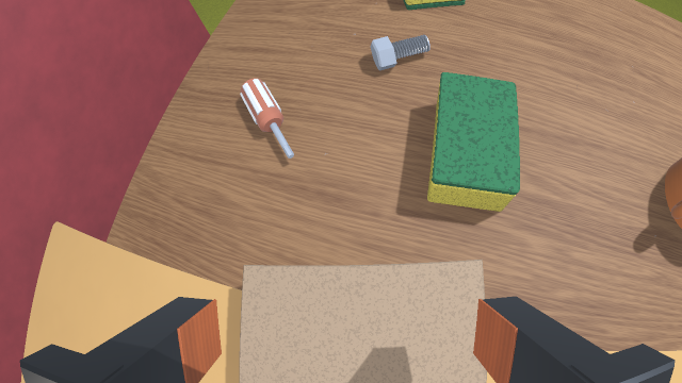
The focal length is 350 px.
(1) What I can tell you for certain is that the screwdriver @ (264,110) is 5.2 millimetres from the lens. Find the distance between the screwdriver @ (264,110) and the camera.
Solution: That 5.2 millimetres doesn't fit this picture. I'd estimate 264 millimetres.
